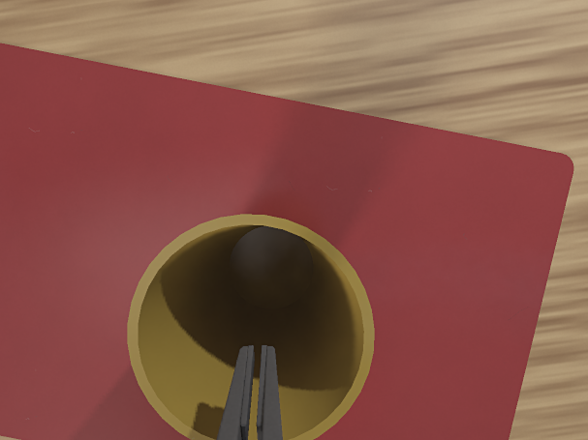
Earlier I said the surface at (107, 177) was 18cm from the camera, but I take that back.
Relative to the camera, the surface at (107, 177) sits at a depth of 24.2cm.
